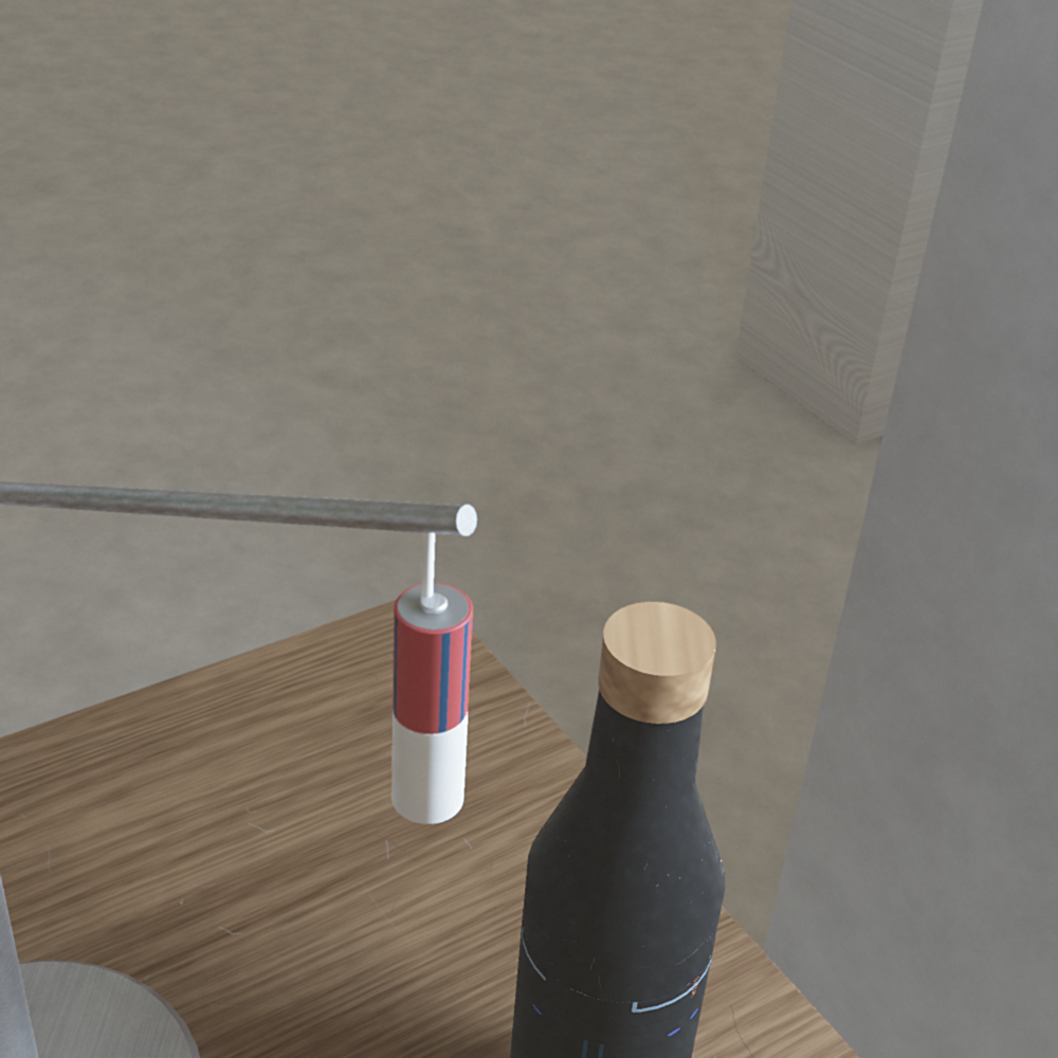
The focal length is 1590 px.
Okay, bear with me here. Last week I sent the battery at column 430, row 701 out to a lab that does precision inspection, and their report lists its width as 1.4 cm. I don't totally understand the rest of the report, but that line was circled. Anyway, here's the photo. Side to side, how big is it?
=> 1.4 cm
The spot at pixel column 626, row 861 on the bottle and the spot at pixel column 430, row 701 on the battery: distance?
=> 17.4 cm
